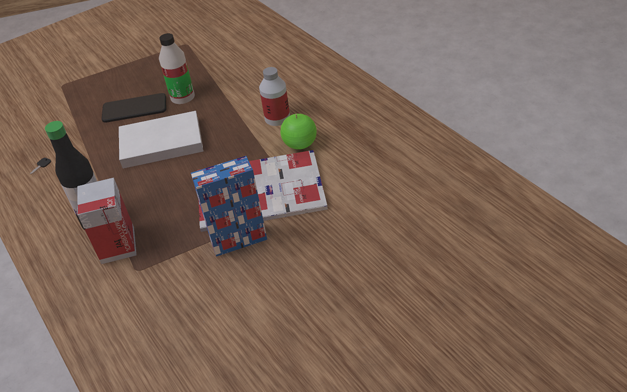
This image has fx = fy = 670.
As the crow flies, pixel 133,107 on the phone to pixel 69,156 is 394 millimeters.
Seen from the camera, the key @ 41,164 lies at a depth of 1423 millimeters.
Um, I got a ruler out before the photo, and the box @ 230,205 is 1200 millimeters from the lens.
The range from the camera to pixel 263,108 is 1530 millimeters.
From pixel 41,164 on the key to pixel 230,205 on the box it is 568 millimeters.
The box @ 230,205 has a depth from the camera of 1200 millimeters.
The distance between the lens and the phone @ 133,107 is 1629 millimeters.
